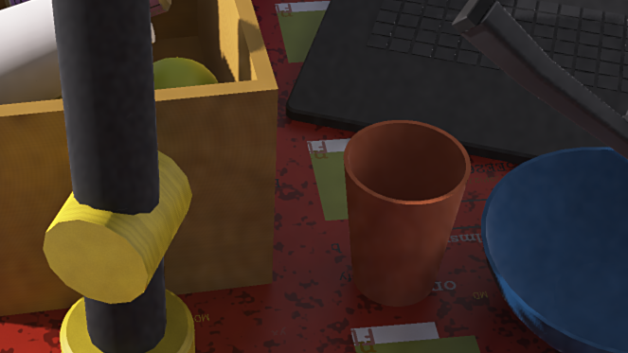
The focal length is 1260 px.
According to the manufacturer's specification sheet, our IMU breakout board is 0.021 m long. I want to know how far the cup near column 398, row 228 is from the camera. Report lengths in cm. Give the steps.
True span ≈ 12.4 cm
Opposite edges: (407, 120), (407, 305)
Span in pixels = 305 − 120 = 185 px
Depth = focal length × true span ÷ span in pixels = 1260 × 12.4 ÷ 185 = 84.5 cm
